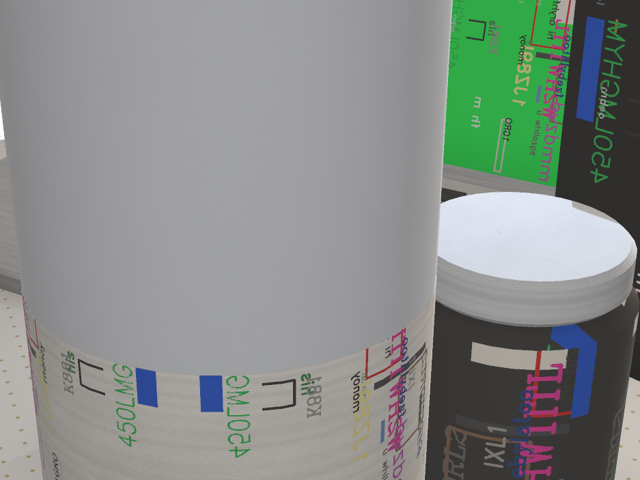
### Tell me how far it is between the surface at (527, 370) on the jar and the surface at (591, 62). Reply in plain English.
They're about 178 millimeters apart.

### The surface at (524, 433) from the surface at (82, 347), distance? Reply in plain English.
Around 171 millimeters.

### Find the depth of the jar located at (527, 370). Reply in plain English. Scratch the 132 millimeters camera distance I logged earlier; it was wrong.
About 341 millimeters.

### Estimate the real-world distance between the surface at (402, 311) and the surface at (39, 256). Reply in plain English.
The distance is about 70 millimeters.

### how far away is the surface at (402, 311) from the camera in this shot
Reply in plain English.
The camera is 229 millimeters from the surface at (402, 311).

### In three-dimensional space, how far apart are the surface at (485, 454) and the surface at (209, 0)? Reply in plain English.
approx 211 millimeters

